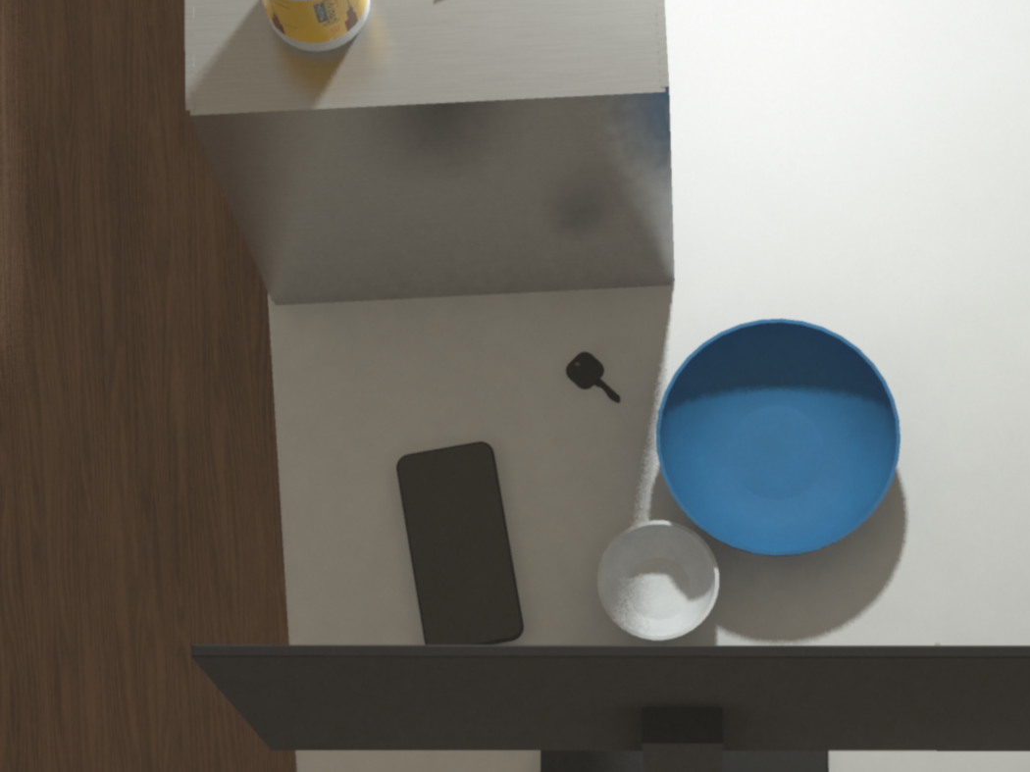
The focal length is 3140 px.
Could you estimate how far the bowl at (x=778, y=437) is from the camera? 2.47 m
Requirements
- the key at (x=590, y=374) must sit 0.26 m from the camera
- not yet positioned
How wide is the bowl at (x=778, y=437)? 0.19 m
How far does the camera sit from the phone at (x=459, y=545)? 2.45 m
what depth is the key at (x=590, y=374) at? 2.49 m
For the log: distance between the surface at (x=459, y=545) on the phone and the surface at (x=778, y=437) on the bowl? 0.26 m
